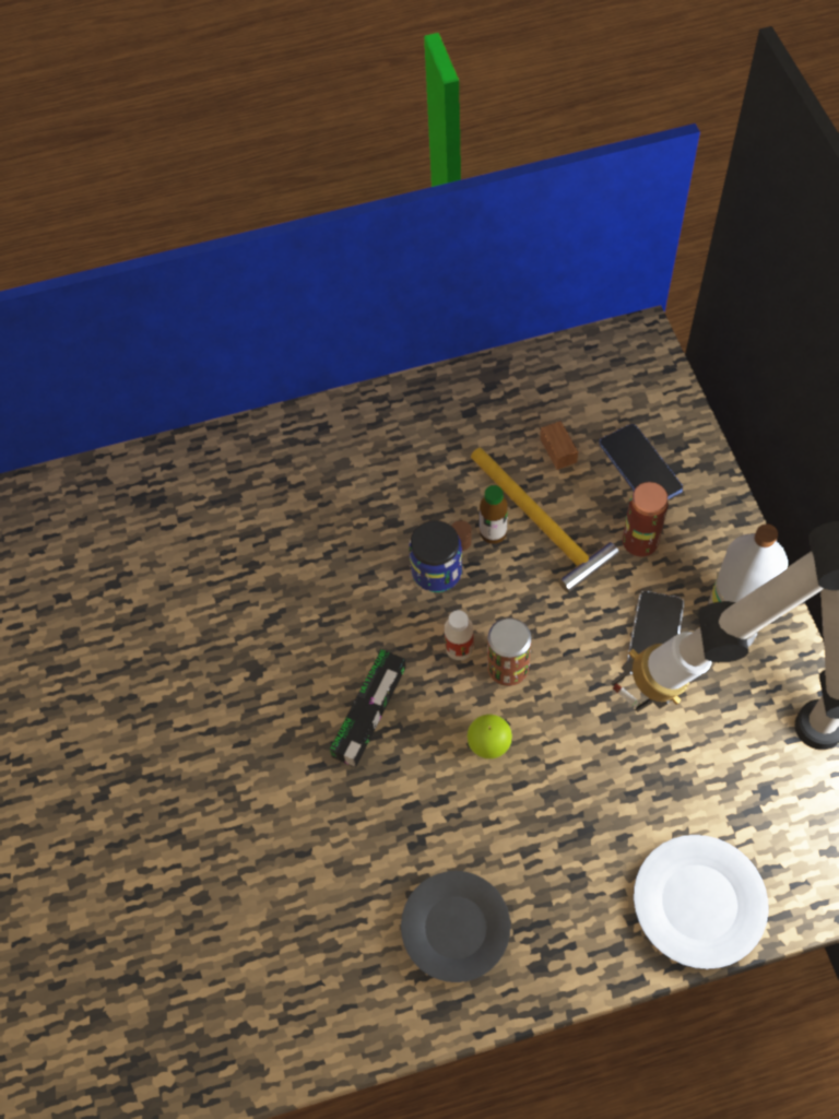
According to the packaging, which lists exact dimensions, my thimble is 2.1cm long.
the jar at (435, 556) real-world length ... 12cm
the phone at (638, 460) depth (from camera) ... 219cm
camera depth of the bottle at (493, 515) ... 205cm
